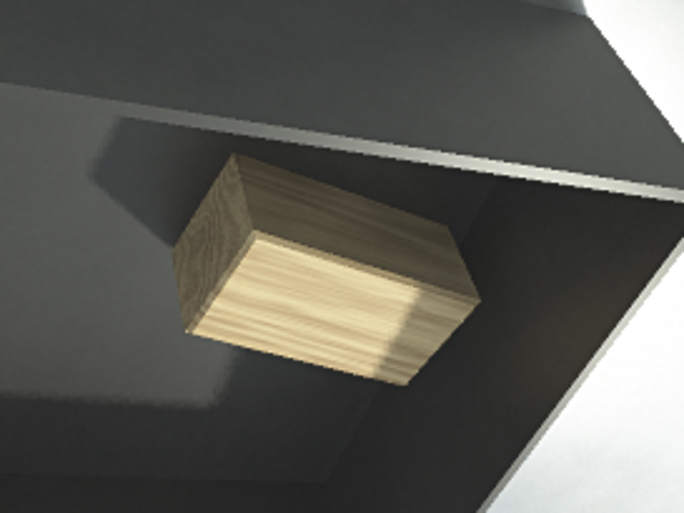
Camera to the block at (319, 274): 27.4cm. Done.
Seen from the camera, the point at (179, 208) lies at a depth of 29.4cm.
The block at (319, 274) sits 27.4cm from the camera.
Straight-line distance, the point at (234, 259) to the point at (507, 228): 8.6cm.
